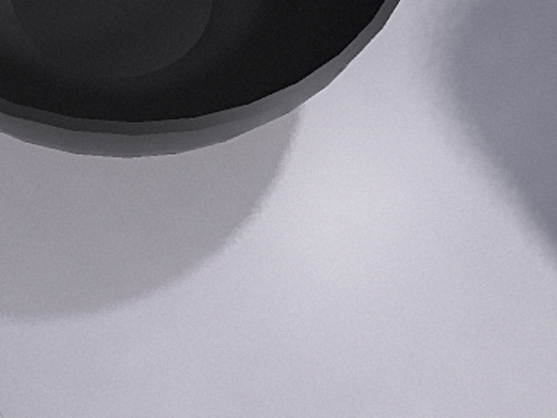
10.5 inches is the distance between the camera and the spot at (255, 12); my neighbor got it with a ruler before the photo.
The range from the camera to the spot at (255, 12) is 10.5 inches.
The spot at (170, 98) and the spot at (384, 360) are 3.7 inches apart.
